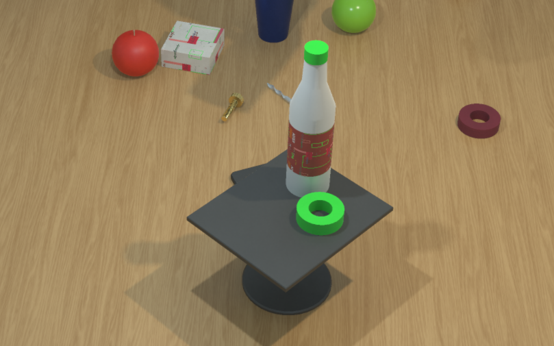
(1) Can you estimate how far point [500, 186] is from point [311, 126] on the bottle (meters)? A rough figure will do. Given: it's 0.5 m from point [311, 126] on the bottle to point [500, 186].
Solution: 0.5 m
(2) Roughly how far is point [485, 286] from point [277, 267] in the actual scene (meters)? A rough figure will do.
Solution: 0.4 m
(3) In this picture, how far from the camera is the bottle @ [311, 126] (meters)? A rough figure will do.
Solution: 1.7 m
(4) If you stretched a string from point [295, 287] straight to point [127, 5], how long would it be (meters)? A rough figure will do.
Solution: 0.9 m
